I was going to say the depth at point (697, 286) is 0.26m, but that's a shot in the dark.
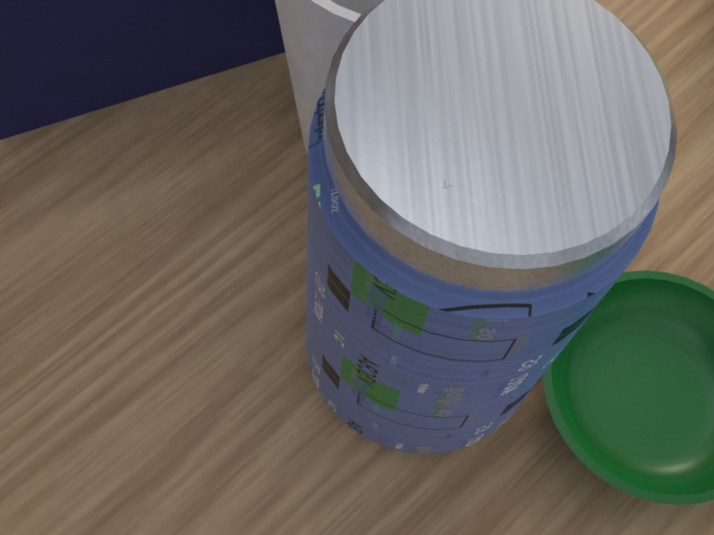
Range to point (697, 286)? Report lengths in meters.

0.32

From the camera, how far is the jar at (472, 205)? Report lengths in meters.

0.18

